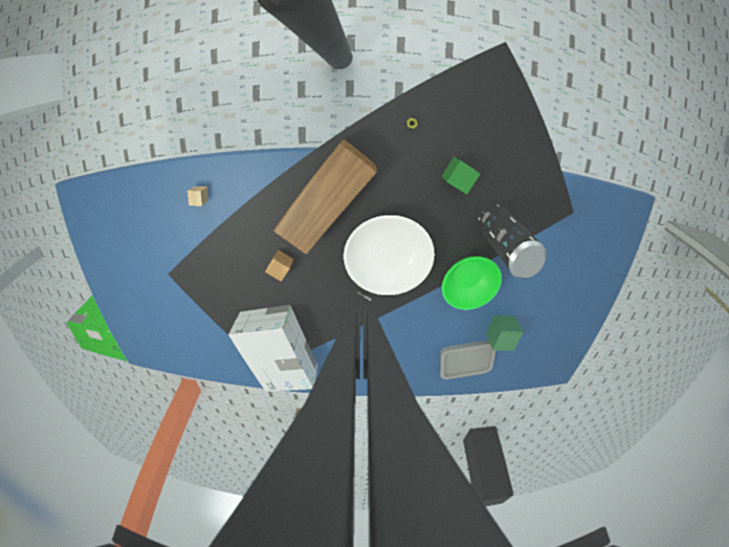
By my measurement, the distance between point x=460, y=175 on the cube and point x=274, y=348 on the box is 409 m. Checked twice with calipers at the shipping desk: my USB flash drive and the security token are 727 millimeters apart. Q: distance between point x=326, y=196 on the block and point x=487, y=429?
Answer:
About 2361 millimeters, straight-line.
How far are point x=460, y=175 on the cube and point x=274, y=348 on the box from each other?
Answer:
About 409 millimeters, going by the photo. Is 409 m a typo?
